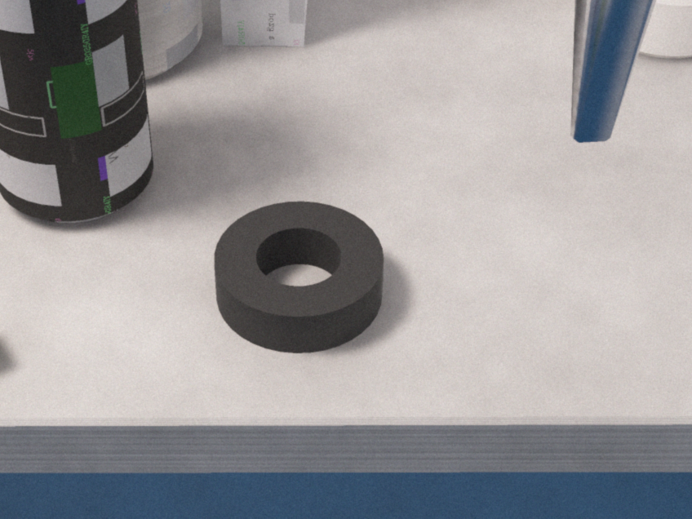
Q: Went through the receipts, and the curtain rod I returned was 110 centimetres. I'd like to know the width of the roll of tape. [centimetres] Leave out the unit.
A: 6.2
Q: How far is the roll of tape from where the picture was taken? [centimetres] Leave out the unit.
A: 51.1
